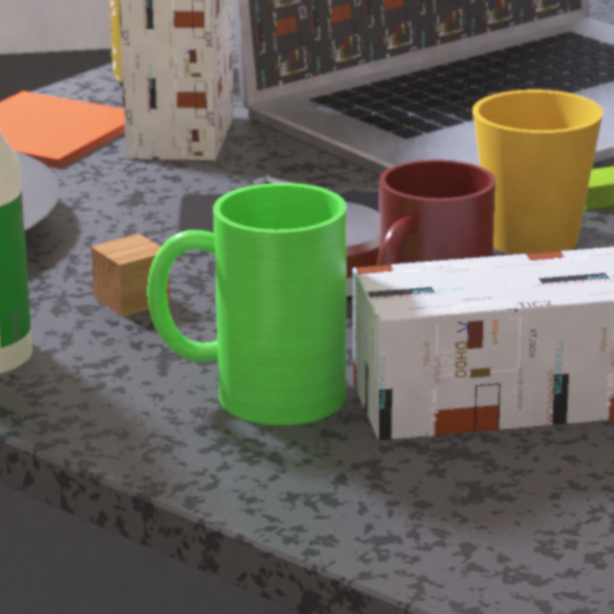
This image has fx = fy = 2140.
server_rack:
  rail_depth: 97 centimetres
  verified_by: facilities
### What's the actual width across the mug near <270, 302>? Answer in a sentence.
The mug near <270, 302> has a width of 10.6 centimetres.

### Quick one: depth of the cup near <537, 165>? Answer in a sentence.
The distance between the lens and the cup near <537, 165> is 129.4 centimetres.

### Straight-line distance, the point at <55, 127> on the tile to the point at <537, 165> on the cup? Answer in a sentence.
In the real scene, the point at <55, 127> on the tile and the point at <537, 165> on the cup are separated by 40.6 centimetres, point to point.

